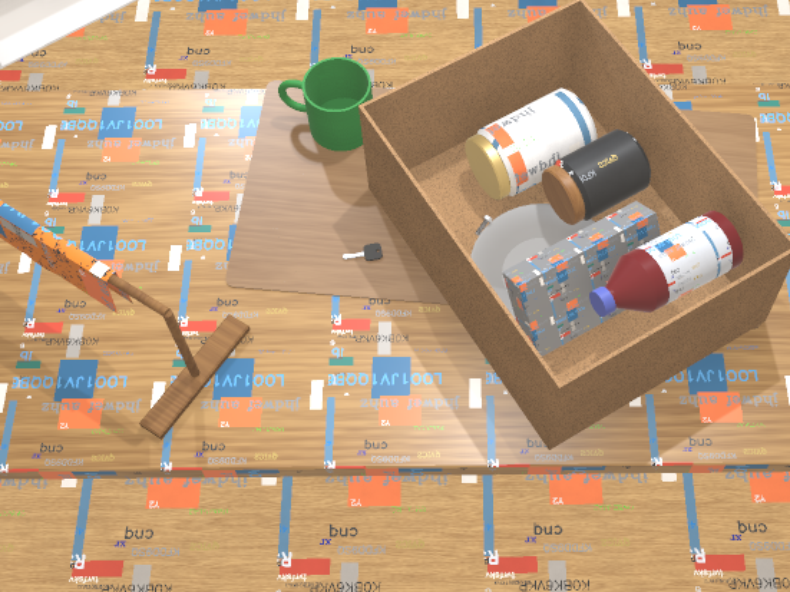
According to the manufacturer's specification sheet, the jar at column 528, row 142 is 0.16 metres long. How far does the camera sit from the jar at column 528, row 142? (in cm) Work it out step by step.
Real size ≈ 16.0 cm (given)
Endpoints: (474, 174), (589, 113)
Size in the image = √((589 - 474)² + (174 - 113)²) = 130 px
Focal length ≈ 1230 px
Depth = focal length × real size / size in the image = 1230 × 16.0 / 130 = 151.4 cm
